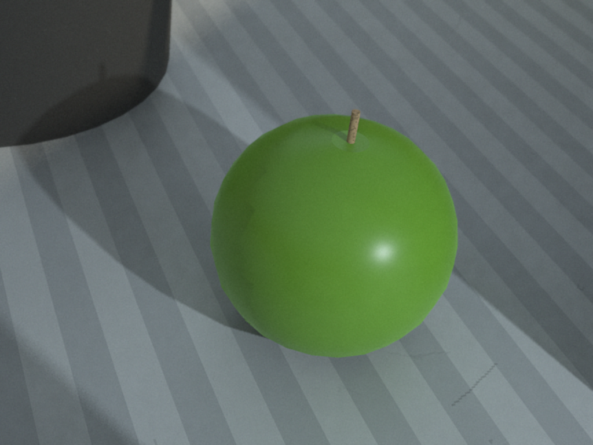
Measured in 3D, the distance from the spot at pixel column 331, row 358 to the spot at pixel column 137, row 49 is 16.5 cm.
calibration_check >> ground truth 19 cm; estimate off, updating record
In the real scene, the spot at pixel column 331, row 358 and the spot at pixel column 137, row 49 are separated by 19 cm, point to point.
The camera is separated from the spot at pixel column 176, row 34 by 49.4 cm.
